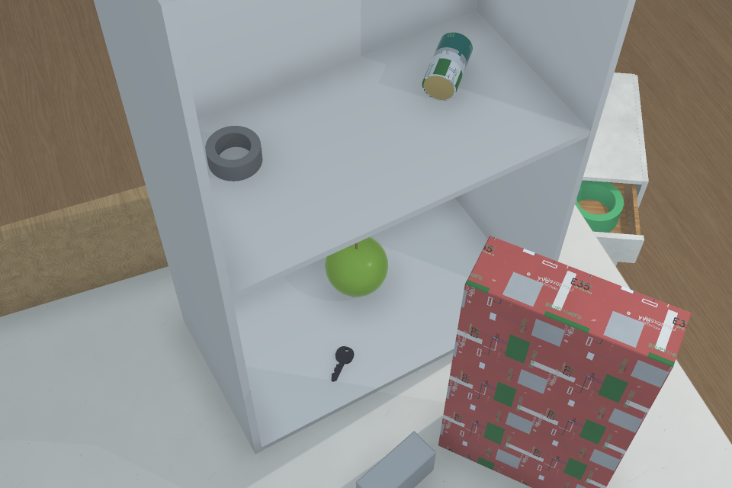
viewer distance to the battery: 89.1 cm.
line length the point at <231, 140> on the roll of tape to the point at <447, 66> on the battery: 21.2 cm.
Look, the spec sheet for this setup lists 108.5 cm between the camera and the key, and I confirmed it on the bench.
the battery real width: 3.1 cm.
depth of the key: 108.5 cm.
